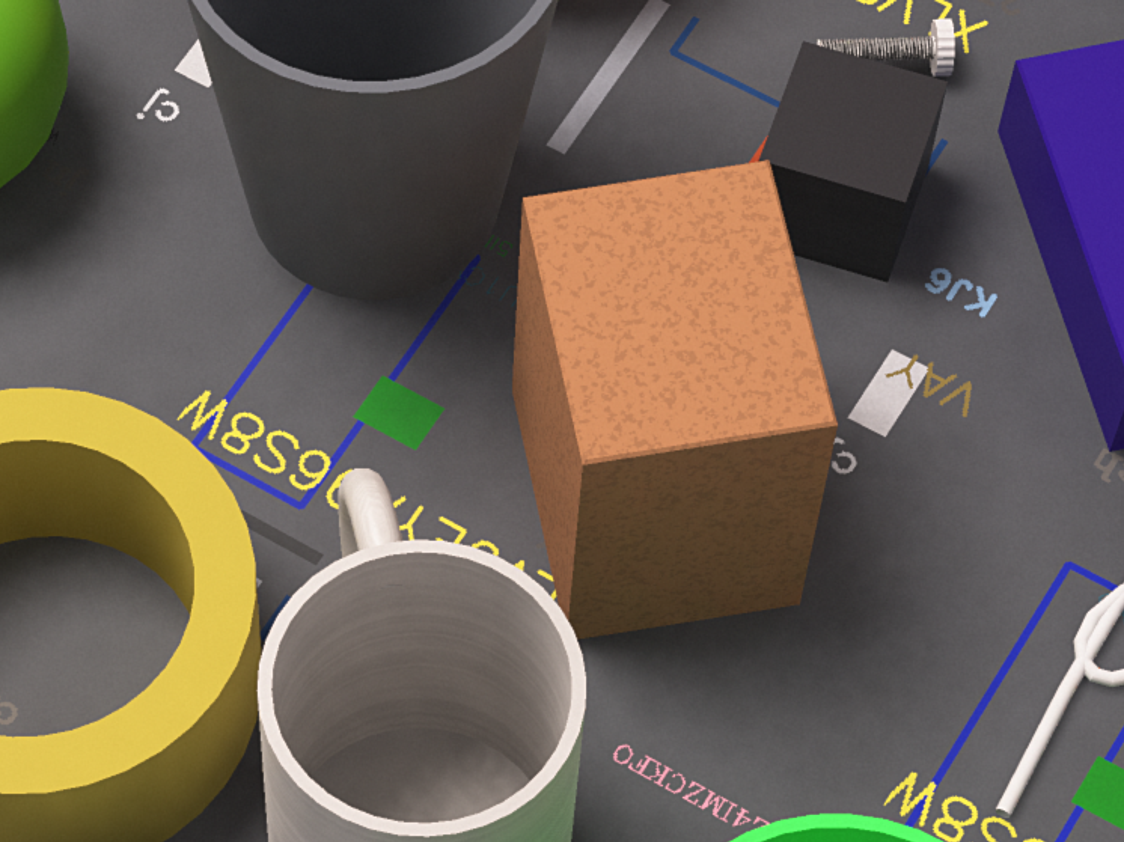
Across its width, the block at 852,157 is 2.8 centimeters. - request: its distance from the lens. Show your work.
Physical size ≈ 2.8 cm (your figure)
Edges: (767, 138), (922, 183)
Size in the image = √((922 − 767)² + (183 − 138)²) = 161 px
Focal length ≈ 3840 px
Depth = focal length × physical size ÷ size in the image = 3840 × 2.8 ÷ 161 = 66.8 cm
